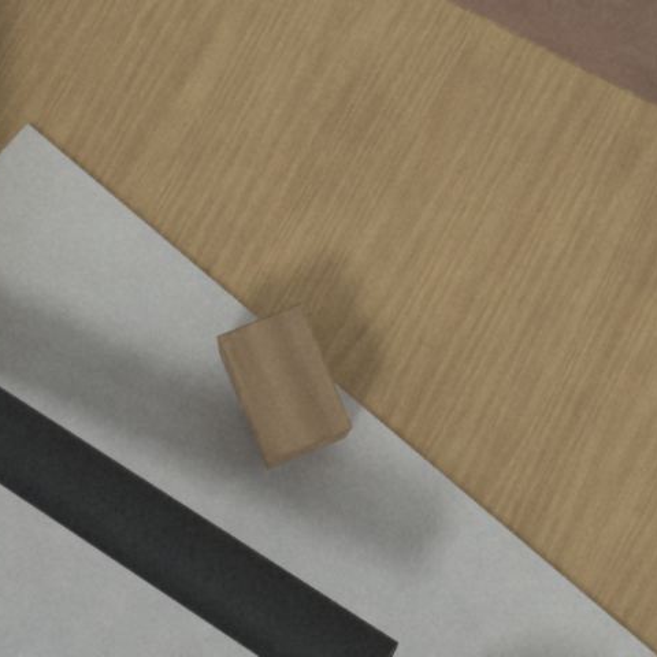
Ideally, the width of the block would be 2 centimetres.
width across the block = 3 centimetres
